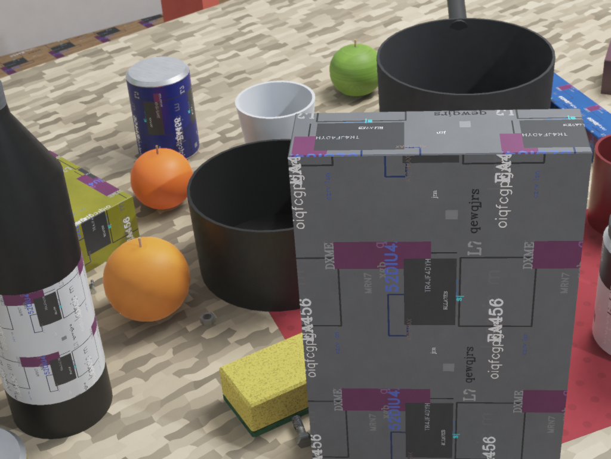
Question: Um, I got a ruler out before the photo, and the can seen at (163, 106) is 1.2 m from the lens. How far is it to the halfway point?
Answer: 0.6 m

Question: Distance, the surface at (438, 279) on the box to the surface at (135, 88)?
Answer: 0.584 m

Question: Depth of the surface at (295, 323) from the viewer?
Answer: 0.995 m

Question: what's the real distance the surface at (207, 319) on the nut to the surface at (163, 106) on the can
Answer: 0.302 m

